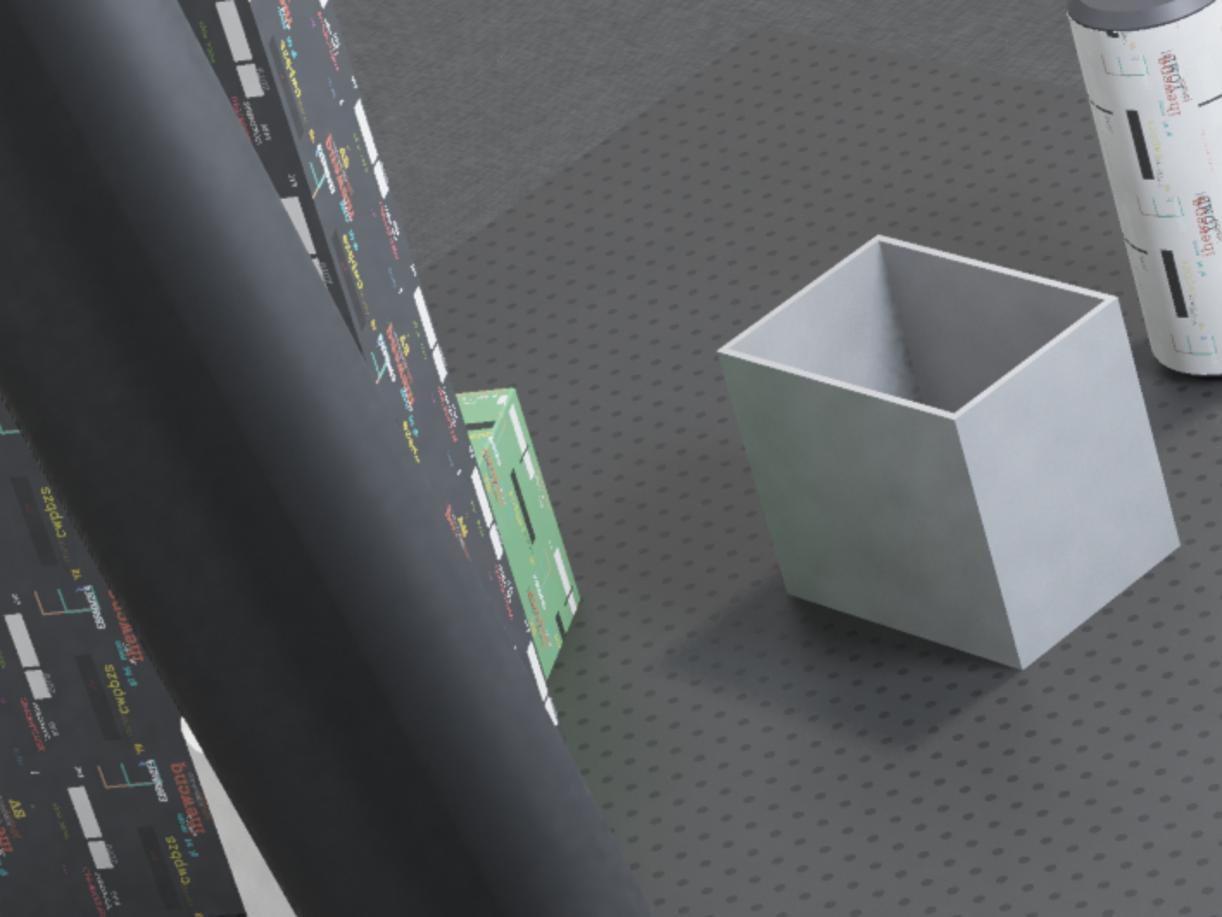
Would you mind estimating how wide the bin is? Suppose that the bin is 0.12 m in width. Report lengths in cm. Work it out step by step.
Physical size = 12.0 cm, as given
No estimate is needed, so the answer is 12.0 cm.
